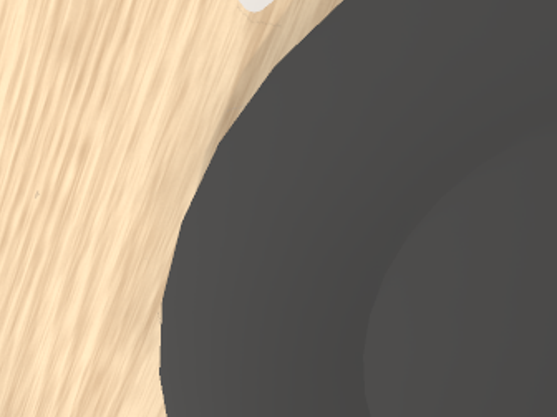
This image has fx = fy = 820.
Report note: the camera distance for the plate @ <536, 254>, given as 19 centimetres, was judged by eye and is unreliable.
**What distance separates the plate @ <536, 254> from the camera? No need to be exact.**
Estimated at 22 centimetres.

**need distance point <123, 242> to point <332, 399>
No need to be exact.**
Roughly 8 centimetres.

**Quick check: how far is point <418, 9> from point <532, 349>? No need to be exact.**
~11 centimetres

